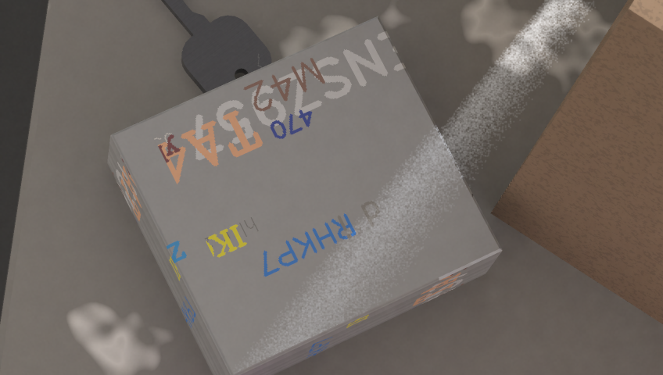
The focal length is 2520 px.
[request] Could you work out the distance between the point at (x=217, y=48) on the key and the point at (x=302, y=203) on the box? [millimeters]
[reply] 61 millimeters
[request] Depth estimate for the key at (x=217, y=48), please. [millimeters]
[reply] 714 millimeters
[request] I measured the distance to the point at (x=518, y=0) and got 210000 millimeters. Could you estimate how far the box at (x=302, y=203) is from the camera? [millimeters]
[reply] 679 millimeters
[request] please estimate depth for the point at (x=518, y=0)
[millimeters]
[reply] Roughly 733 millimeters. The 210000 millimeters figure must have the wrong number or unit.
